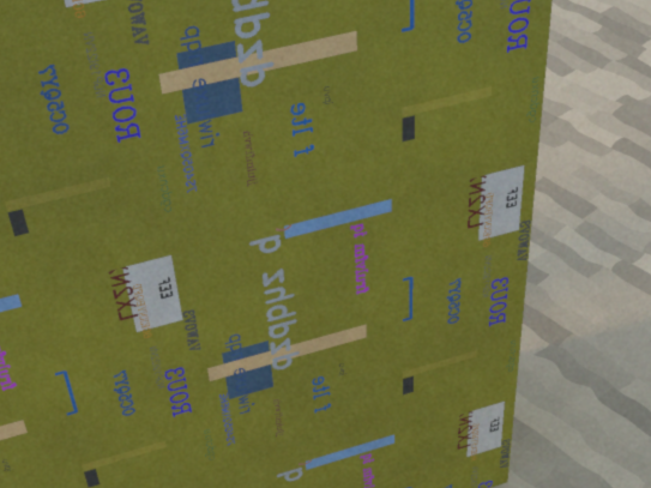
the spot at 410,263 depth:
36.7 centimeters
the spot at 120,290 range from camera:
33.7 centimeters
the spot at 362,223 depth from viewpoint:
35 centimeters
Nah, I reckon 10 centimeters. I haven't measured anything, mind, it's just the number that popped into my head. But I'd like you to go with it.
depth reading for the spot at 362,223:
35 centimeters
